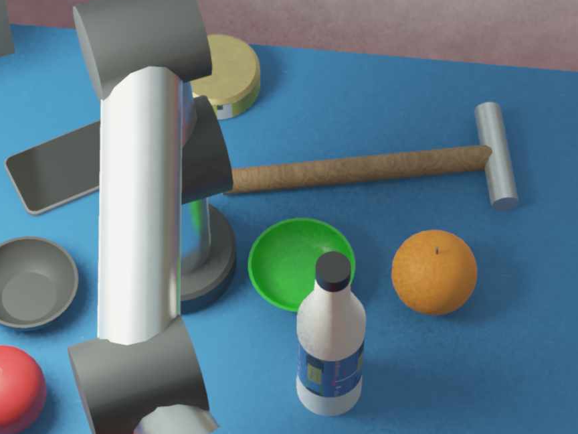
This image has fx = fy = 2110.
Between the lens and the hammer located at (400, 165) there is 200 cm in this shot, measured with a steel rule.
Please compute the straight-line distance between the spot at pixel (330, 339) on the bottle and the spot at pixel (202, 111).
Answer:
22 cm
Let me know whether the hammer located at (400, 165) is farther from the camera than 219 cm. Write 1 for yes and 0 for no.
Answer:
0
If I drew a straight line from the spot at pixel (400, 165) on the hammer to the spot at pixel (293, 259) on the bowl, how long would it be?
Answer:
14 cm
